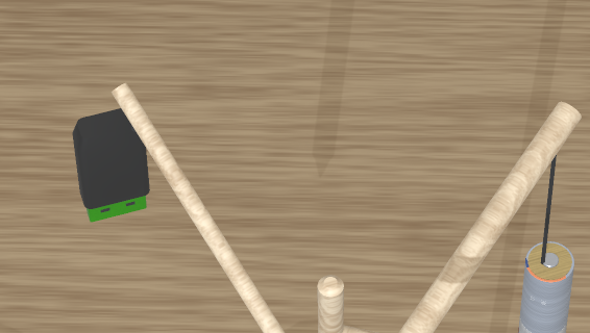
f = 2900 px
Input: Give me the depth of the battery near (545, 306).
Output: 1.085 metres
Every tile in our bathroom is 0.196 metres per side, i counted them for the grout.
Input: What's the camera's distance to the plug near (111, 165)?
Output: 0.98 metres
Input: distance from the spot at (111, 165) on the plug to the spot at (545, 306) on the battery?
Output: 0.195 metres
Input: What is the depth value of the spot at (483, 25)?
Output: 2.335 metres
